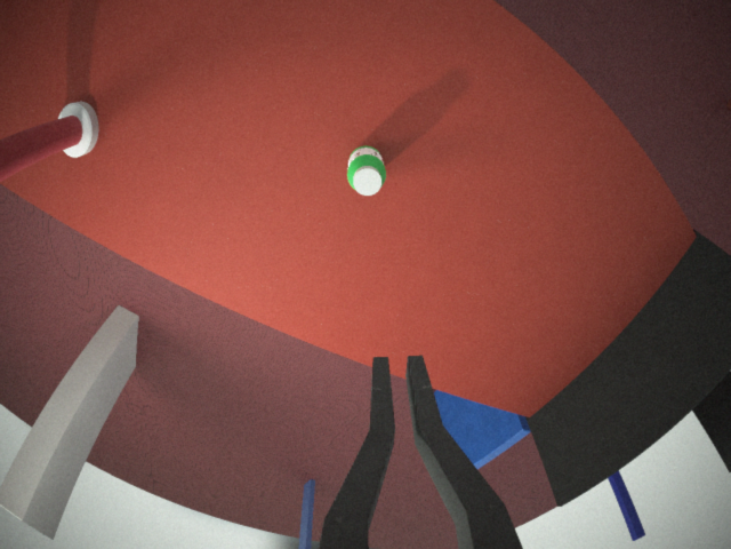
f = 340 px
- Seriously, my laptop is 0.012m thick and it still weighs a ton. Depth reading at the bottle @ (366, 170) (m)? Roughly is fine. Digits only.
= 0.34
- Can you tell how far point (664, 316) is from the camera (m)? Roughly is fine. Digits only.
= 0.52
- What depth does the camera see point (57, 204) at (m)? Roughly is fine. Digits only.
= 0.43
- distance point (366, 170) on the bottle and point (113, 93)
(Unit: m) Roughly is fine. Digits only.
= 0.41
